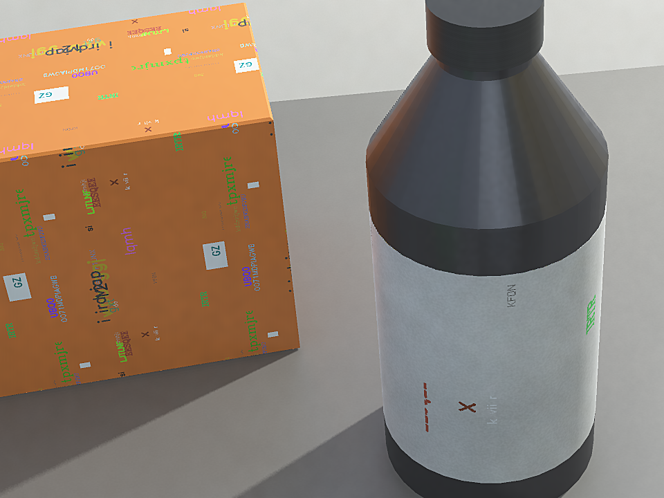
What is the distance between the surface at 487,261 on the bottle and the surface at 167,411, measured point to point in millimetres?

~153 mm

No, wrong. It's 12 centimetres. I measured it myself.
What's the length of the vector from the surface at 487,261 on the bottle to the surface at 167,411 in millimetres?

120 mm

